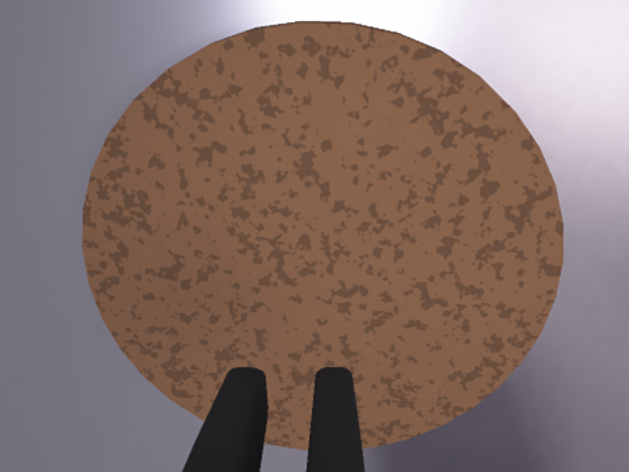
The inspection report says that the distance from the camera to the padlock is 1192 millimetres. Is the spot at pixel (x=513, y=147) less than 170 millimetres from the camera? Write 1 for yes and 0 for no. 1
